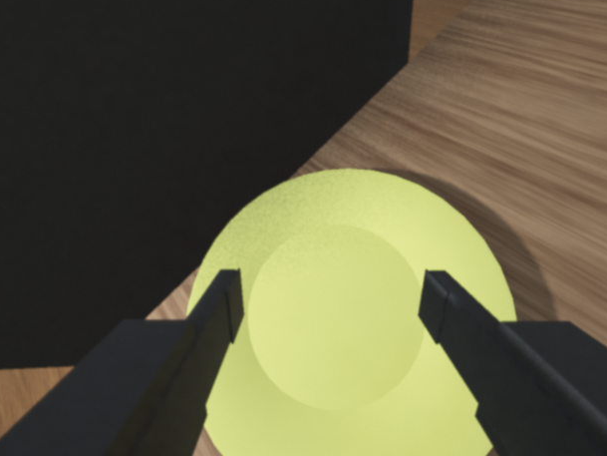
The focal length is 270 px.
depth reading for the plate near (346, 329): 21 centimeters
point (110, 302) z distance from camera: 60 centimeters
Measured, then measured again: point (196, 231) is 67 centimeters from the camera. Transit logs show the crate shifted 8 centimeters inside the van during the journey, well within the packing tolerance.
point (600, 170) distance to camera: 22 centimeters
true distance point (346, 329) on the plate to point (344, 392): 5 centimeters
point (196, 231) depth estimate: 67 centimeters
